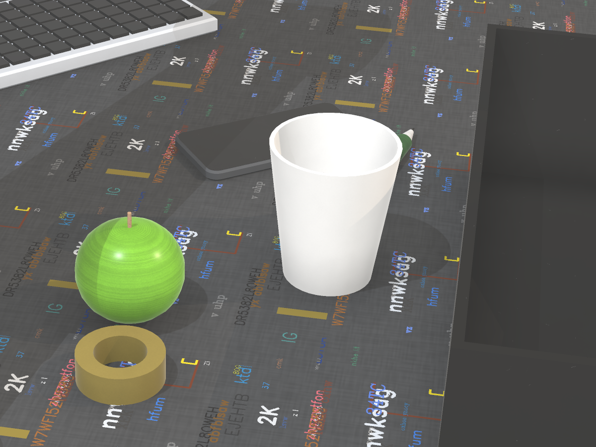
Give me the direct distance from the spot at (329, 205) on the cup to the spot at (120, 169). 23.4 centimeters
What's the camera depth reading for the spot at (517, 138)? 112.1 centimeters
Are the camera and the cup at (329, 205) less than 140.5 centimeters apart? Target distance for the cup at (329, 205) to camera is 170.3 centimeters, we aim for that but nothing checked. yes
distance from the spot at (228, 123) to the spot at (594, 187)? 28.2 centimeters
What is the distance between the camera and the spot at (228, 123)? 117.5 centimeters
